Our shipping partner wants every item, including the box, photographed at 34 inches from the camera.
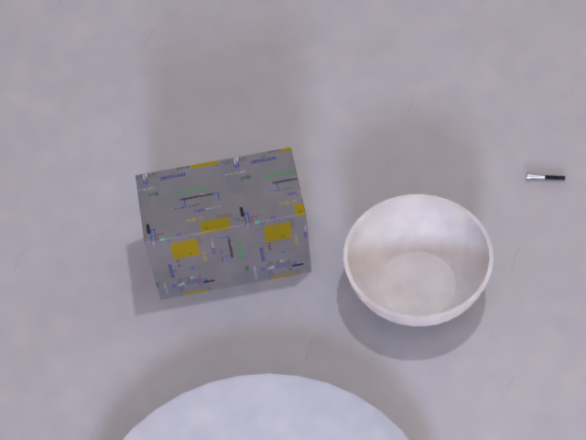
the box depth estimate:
36.6 inches
